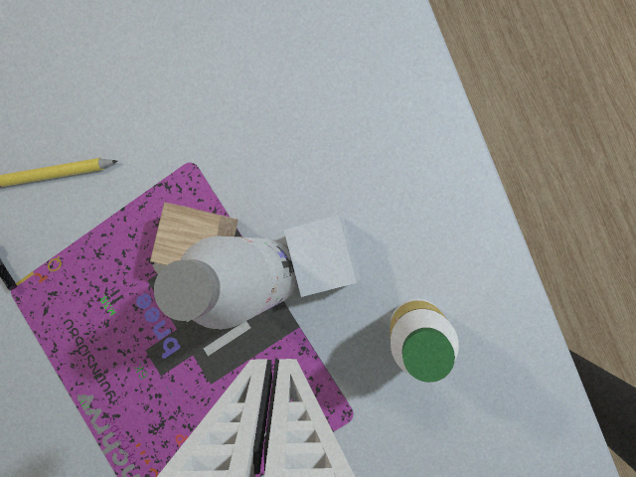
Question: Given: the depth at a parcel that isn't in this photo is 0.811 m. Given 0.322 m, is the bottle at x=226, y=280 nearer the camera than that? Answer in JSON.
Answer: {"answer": true}

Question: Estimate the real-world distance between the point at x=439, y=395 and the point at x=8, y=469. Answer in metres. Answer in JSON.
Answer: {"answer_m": 0.389}

